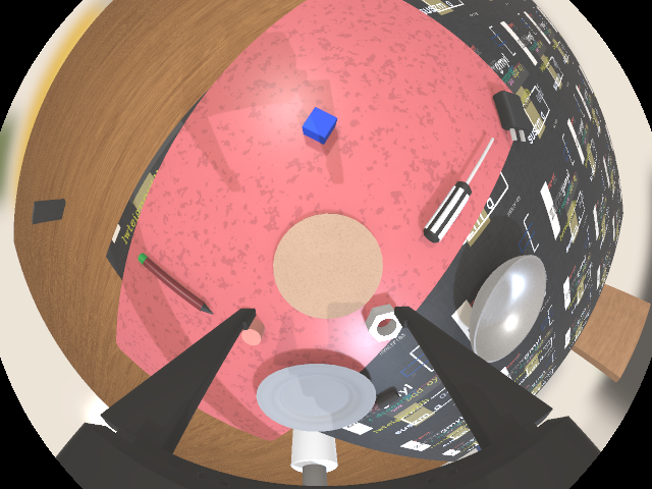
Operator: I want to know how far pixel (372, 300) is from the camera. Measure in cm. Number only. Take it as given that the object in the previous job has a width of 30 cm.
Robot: 20.3
